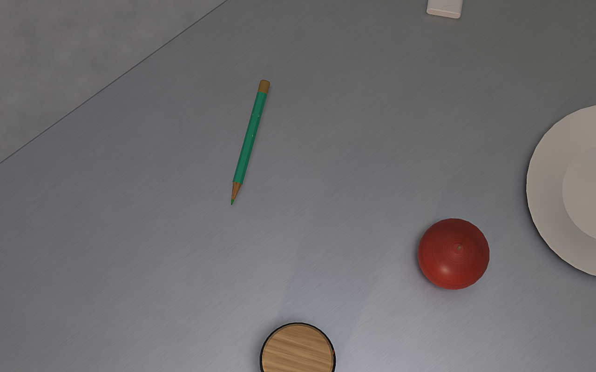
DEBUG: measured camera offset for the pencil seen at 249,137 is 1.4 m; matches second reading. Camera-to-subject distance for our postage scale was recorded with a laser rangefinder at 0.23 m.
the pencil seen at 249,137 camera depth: 1.4 m
